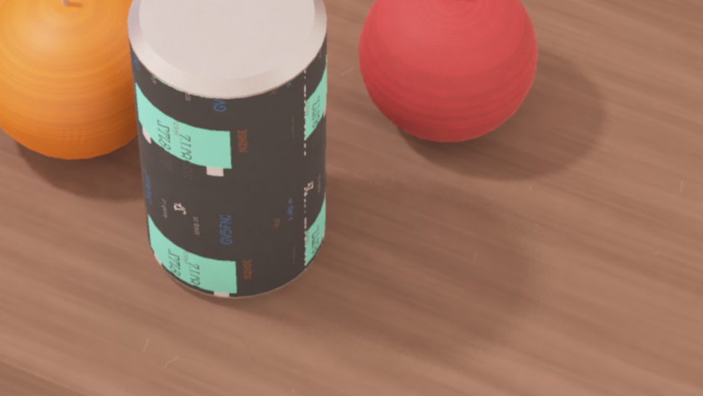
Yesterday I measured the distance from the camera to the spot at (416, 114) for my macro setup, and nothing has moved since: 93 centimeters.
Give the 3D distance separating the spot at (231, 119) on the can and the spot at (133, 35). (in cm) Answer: 4.8
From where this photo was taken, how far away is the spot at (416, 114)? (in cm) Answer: 93
